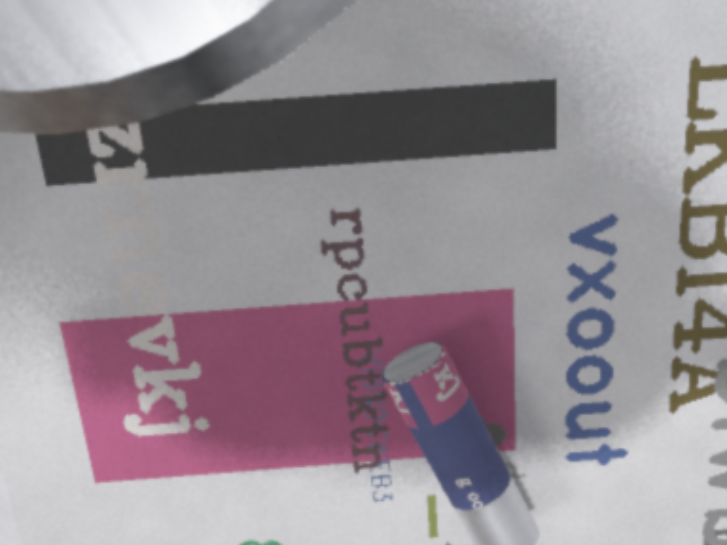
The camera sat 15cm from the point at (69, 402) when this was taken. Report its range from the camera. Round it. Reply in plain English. The camera sees the point at (69, 402) at a depth of 15cm.
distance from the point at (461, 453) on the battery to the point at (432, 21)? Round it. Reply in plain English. The 3D distance between the point at (461, 453) on the battery and the point at (432, 21) comes to 6cm.
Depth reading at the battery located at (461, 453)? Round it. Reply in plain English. Along the camera's viewing axis, the battery located at (461, 453) is 14cm out.
